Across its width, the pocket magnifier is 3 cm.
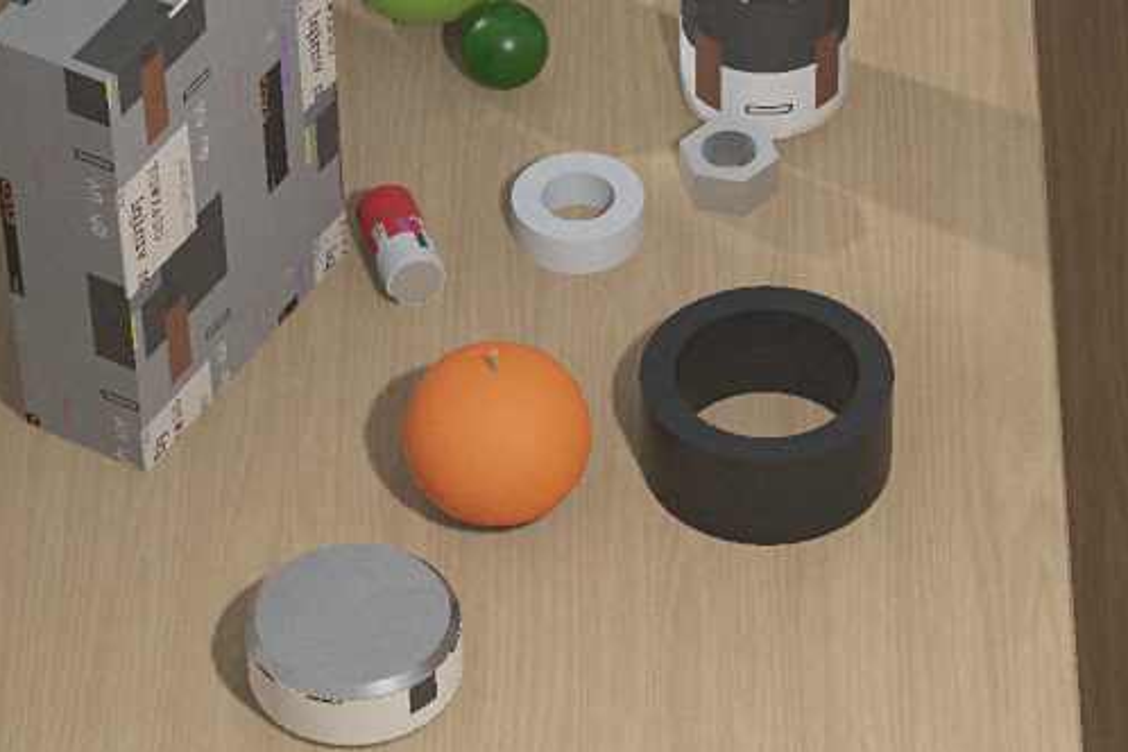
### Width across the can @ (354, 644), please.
~8 cm

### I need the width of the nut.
~4 cm

